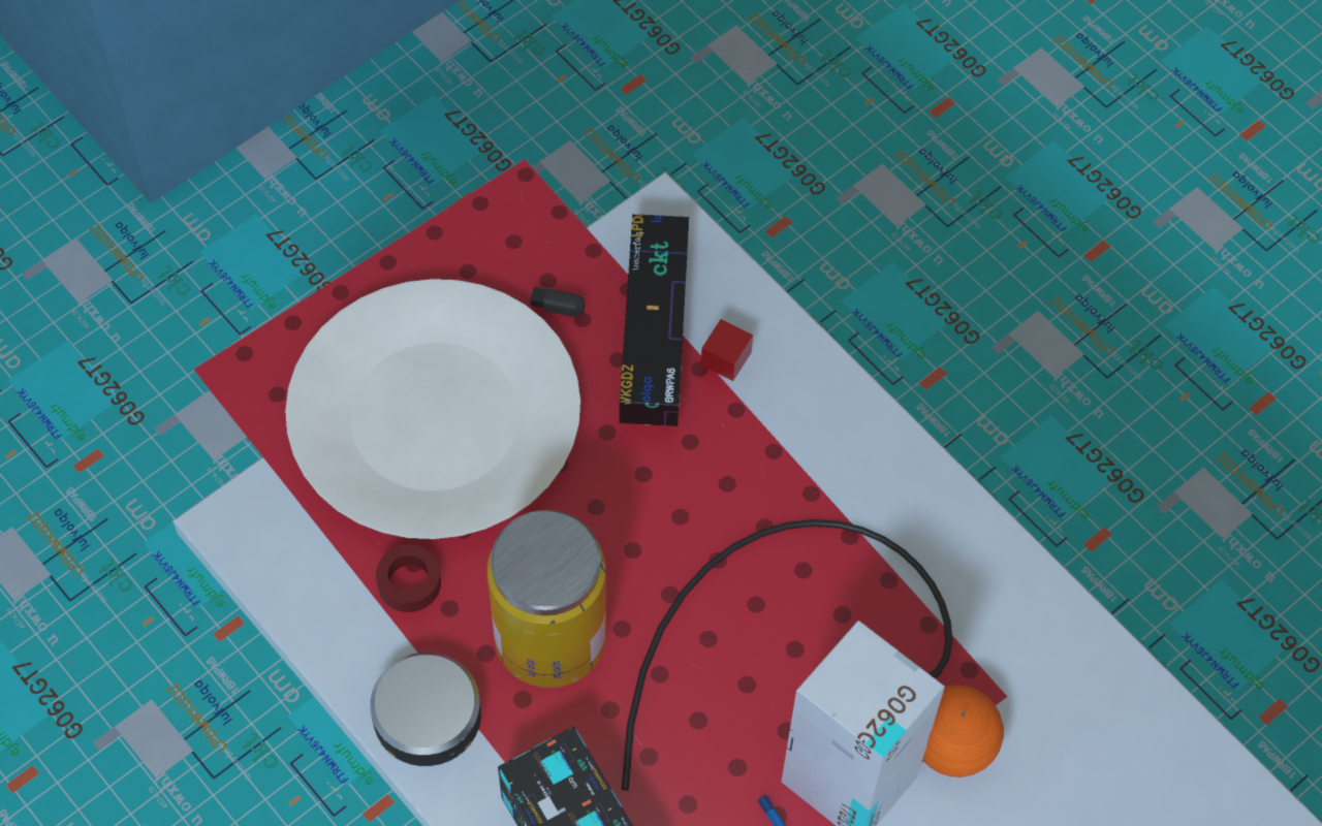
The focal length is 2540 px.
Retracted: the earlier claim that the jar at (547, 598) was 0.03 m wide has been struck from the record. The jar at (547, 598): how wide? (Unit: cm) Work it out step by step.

Depth: about 190.1 cm
Edge pixels: (490, 600), (605, 596)
Size in the image = sqrt((605 - 490)^2 + (600 - 596)^2) = 115 px
Physical size = depth * size in the image / focal length = 190.1 * 115 / 2540 = 8.6 cm
